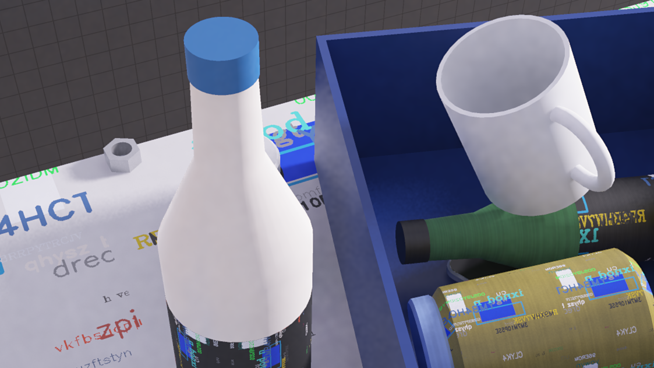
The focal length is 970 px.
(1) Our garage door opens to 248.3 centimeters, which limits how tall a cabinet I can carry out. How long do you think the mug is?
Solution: Along its longest axis, the mug measures 13 centimeters.
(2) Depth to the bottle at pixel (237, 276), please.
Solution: Seen from the camera, the bottle at pixel (237, 276) lies at a depth of 44.6 centimeters.
